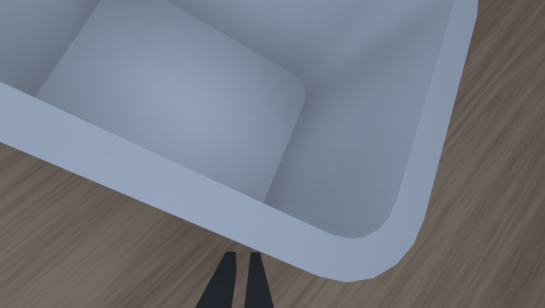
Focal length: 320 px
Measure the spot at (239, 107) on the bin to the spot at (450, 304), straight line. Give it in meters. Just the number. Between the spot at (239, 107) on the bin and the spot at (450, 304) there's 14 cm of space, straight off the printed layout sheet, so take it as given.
0.14
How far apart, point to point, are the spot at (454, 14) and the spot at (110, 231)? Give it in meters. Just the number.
0.122
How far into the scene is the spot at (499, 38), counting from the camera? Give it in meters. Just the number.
0.203
